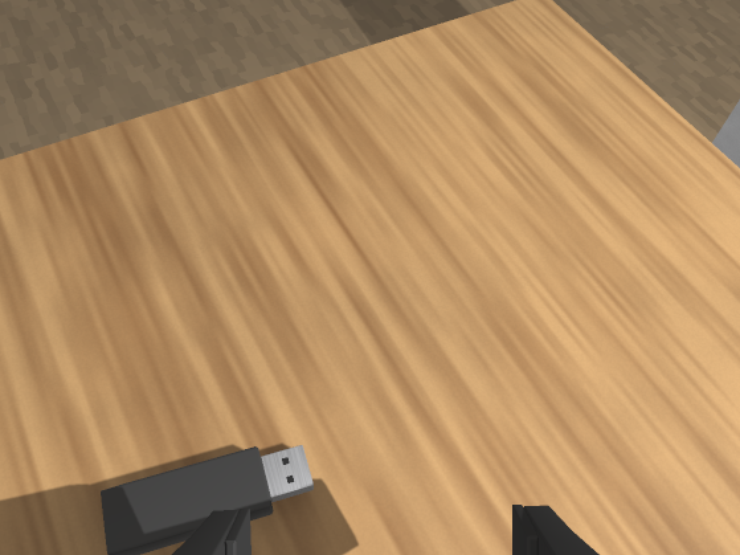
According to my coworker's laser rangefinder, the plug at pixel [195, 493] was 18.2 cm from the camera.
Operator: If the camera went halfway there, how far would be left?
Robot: It works out to 9.1 cm.
